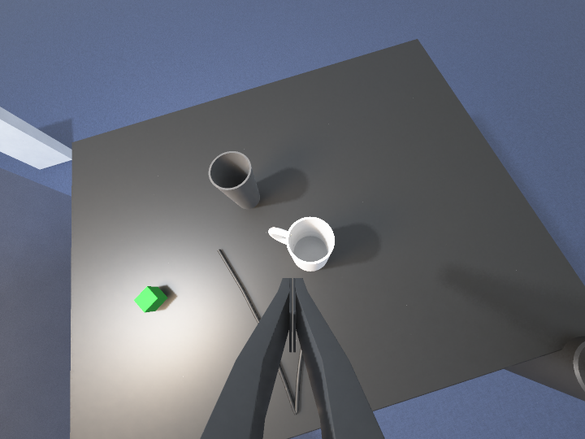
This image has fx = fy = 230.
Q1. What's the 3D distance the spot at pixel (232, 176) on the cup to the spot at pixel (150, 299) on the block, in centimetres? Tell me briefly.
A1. Approximately 24.5 centimetres.

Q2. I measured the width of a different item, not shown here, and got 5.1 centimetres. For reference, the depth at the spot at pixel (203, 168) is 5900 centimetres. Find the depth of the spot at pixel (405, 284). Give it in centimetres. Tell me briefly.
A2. Depth: 38.6 centimetres.

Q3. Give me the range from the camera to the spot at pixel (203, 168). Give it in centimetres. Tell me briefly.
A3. I think there's been a mix-up: it looks like 48.3 centimetres, not 5900 centimetres.

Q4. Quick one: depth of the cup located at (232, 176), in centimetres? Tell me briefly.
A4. Around 41 centimetres.

